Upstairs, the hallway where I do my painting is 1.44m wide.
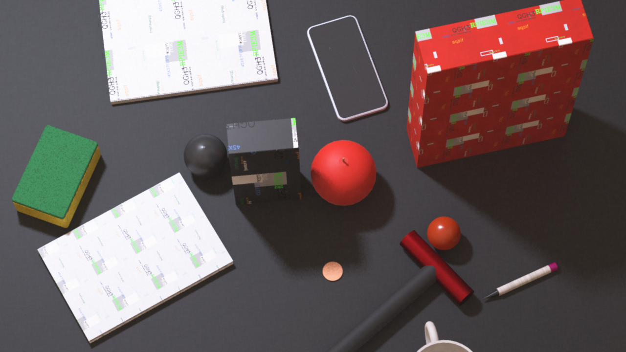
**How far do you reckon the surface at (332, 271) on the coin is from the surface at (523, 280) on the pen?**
roughly 0.24m

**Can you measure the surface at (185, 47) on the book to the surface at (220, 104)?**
Just about 0.09m.

